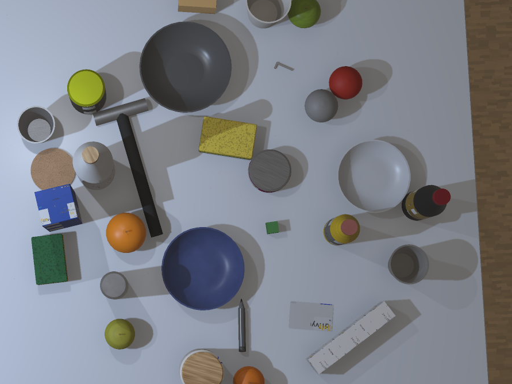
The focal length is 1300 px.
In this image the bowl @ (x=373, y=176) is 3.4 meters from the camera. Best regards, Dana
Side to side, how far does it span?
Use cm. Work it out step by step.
Distance ~ 340.0 cm, as given
Endpoints: (337, 176), (410, 176)
Apparent size = 410 - 337 = 73 px
Actual size = distance * apparent size / focal length = 340.0 * 73 / 1300 = 19.1 cm
